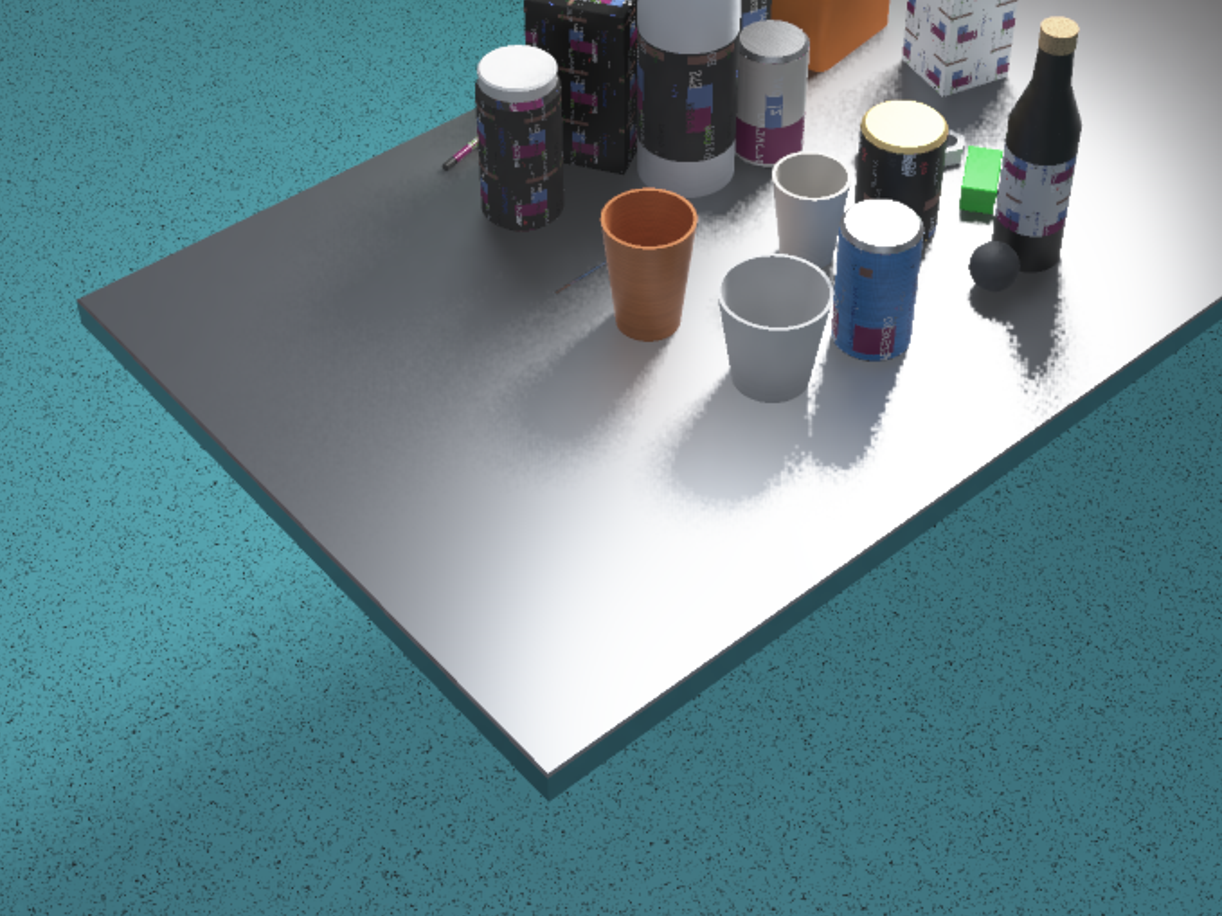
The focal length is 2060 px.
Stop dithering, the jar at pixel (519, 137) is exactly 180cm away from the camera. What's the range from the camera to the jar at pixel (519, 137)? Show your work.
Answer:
Depth = 180.0 cm (your figure)
So the depth is 180.0 cm.
